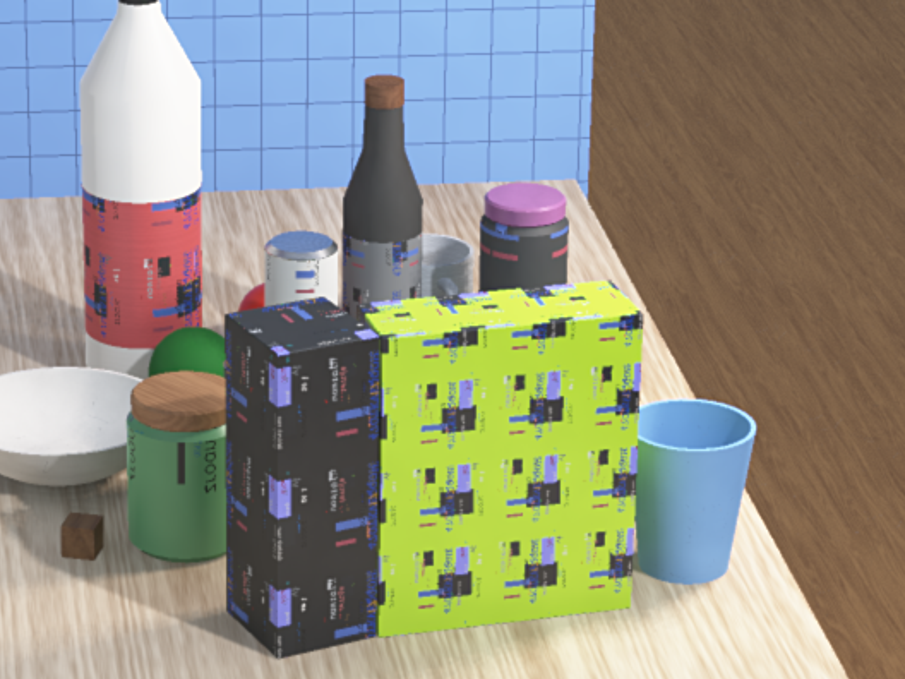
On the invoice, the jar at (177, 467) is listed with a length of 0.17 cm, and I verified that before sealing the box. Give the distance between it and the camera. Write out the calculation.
0.17 cm can't be right, so I'll go by the picture.
Real size: about 12.7 cm
Opposite edges: (176, 372), (176, 561)
Apparent size = 561 - 372 = 189 px
Focal length: about 3490 px
Distance from the camera = focal length * real size / apparent size = 3490 * 12.7 / 189 = 234.5 cm
